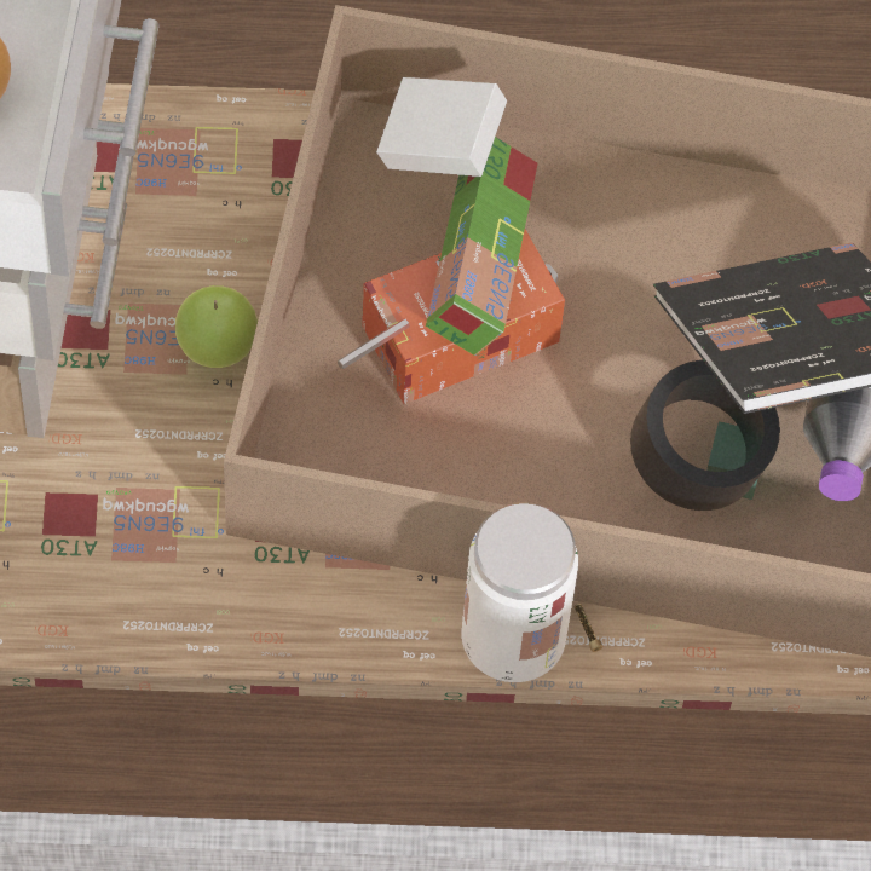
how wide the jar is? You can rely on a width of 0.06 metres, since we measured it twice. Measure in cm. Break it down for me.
True size ≈ 6.0 cm (from the question)
No estimate is needed, so the answer is 6.0 cm.
